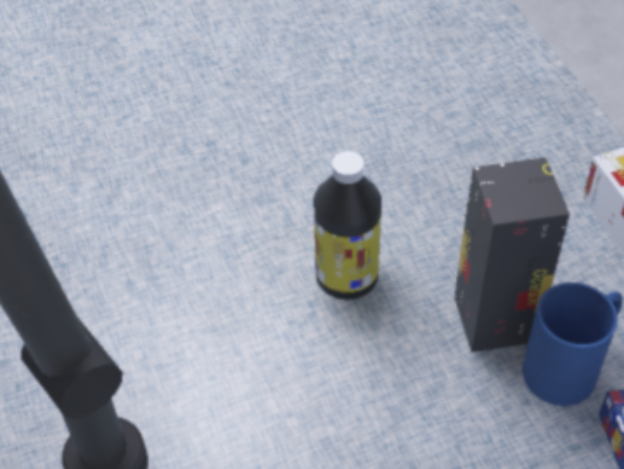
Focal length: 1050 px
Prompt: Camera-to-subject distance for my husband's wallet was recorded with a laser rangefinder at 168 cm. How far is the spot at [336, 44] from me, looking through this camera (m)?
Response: Approximately 1.391 meters.

